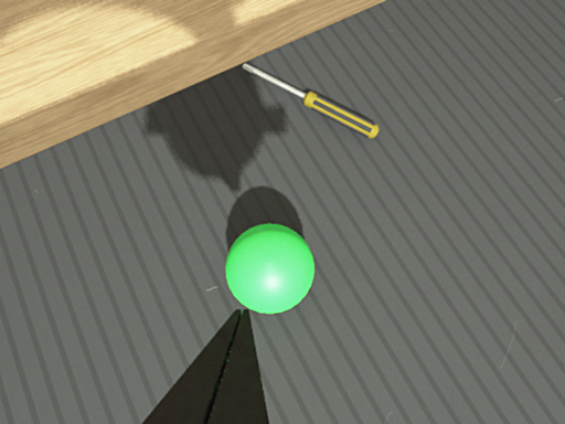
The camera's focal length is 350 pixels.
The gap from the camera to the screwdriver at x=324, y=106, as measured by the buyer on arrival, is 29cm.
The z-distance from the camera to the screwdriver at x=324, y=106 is 29cm.
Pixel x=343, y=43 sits 32.6cm from the camera.
